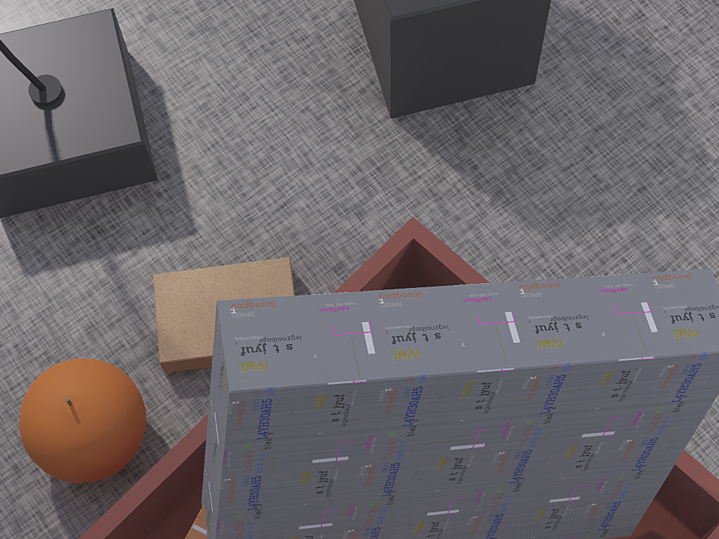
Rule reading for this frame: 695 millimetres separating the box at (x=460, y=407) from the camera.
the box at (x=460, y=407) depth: 695 millimetres
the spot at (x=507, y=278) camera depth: 996 millimetres
